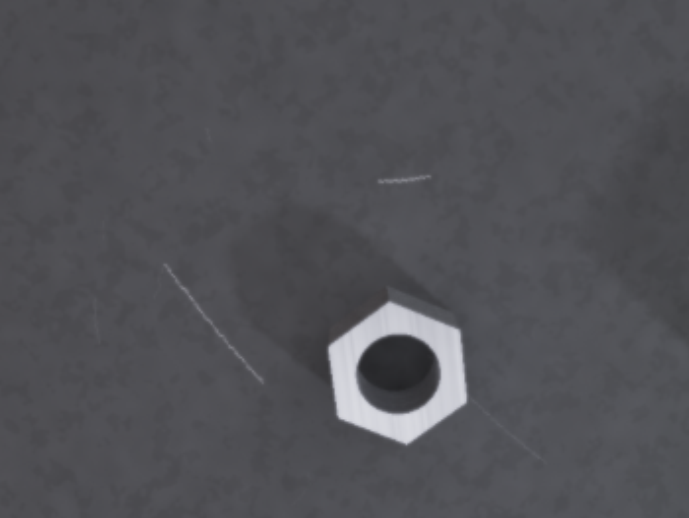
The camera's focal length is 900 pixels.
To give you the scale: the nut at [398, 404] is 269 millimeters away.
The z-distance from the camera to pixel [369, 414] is 261 millimeters.
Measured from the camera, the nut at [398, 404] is 269 millimeters away.
